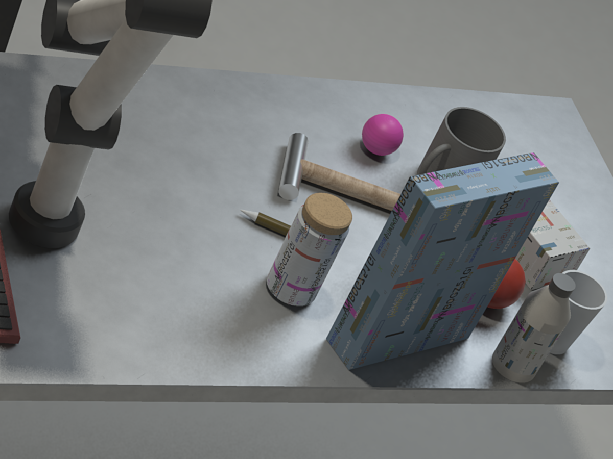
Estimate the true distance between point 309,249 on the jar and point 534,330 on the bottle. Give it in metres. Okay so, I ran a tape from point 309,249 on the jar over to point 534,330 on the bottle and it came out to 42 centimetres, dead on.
0.42

